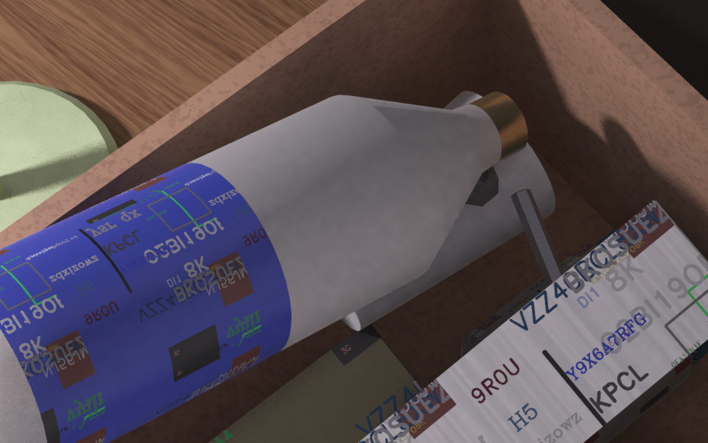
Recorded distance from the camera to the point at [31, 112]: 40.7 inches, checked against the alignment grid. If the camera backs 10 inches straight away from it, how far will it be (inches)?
50.7 inches
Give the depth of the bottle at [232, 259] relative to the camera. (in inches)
29.6 inches
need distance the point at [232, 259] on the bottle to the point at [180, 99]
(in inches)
12.3 inches
